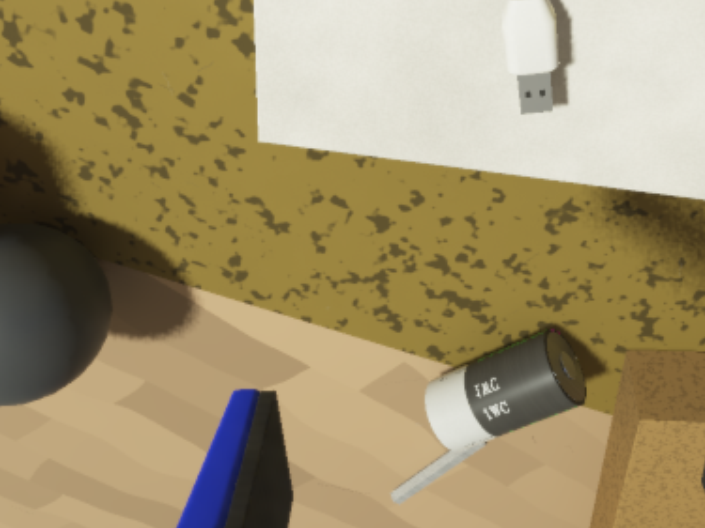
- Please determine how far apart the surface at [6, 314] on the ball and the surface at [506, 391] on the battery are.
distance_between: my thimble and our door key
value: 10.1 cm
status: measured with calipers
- Approx. 18.3 cm
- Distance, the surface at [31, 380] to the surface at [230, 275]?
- Approx. 8 cm
